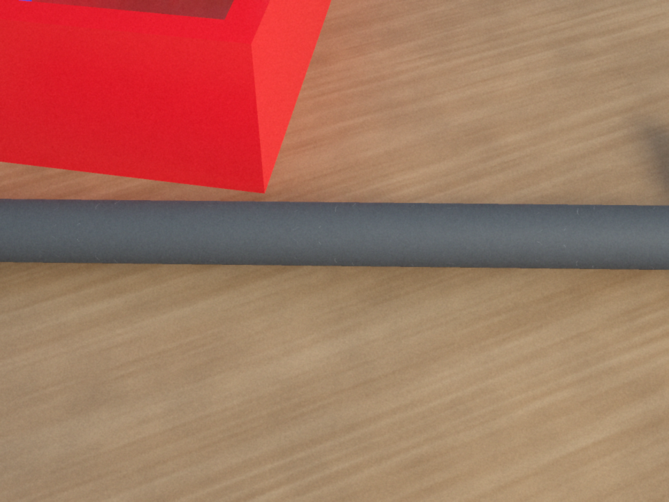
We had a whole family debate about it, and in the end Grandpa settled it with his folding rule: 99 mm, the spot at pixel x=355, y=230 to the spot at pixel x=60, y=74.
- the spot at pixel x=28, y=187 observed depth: 289 mm
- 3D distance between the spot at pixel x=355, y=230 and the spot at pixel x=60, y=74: 99 mm
